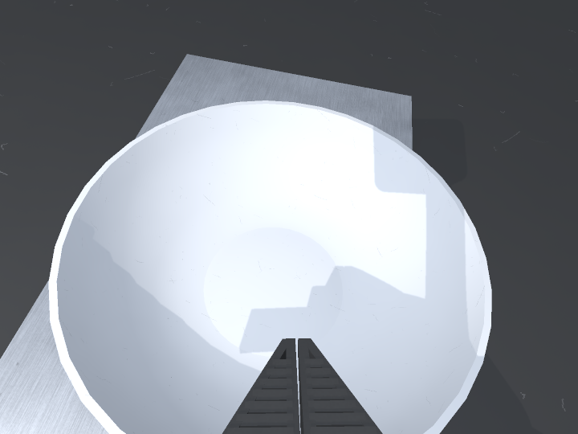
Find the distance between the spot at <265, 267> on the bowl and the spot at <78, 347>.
about 10.5cm
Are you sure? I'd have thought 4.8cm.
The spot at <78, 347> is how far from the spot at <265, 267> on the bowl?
about 10.5cm
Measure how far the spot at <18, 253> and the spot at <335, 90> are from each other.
about 26.5cm
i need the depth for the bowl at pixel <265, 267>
about 22.2cm
